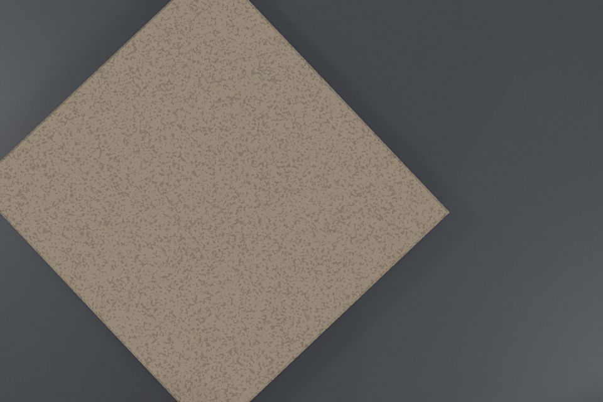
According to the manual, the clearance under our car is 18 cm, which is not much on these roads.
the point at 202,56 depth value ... 31.7 cm.
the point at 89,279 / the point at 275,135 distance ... 7.8 cm.
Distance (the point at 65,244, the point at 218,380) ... 6.7 cm.
